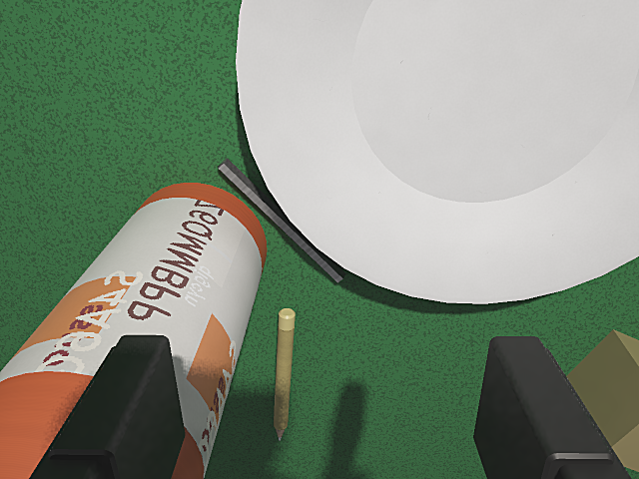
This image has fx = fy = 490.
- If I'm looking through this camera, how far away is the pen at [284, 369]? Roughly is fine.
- 25 cm
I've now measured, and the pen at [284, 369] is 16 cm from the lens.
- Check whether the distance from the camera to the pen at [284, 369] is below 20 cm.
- yes
